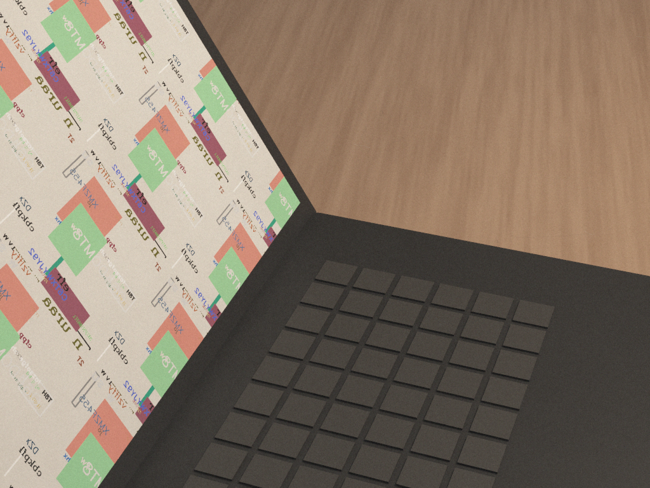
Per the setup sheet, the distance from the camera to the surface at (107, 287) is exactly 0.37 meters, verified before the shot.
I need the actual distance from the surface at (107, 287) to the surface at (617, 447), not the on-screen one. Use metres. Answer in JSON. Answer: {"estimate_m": 0.162}
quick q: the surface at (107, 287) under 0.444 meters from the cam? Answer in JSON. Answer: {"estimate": true}
